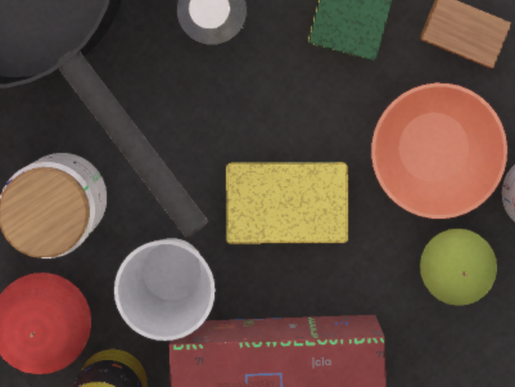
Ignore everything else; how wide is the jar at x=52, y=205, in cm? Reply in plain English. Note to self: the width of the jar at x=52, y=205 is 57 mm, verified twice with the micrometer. 5.7 centimetres
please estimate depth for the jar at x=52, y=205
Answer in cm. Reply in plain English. Depth: 82.4 centimetres.
